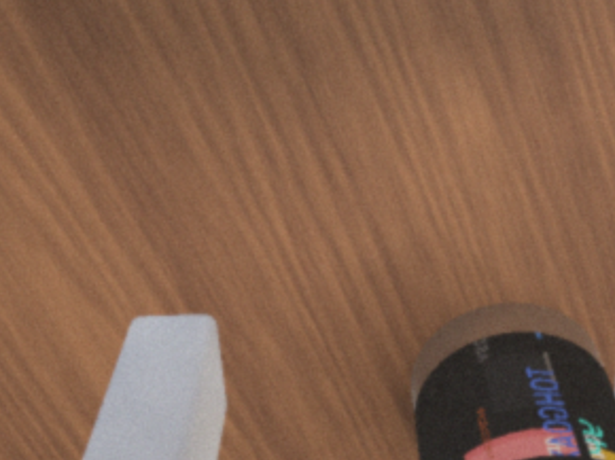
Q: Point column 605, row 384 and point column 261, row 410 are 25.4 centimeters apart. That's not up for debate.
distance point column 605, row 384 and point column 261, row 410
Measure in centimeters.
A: 25.4
